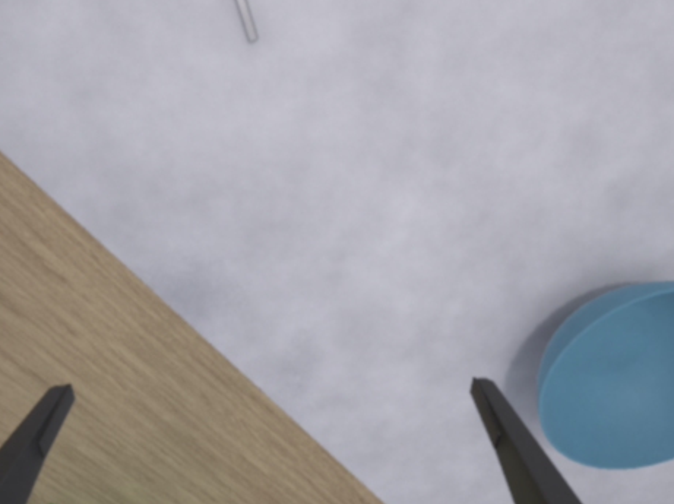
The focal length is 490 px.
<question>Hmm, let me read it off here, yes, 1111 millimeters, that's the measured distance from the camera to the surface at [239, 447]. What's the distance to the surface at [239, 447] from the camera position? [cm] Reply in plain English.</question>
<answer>111.1 centimetres.</answer>
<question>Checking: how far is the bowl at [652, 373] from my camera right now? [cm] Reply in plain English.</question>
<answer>The depth is 39.2 centimetres.</answer>
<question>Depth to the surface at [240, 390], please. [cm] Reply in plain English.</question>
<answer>The depth is 103.7 centimetres.</answer>
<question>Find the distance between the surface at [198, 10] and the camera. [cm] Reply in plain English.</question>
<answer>That's 25 centimetres.</answer>
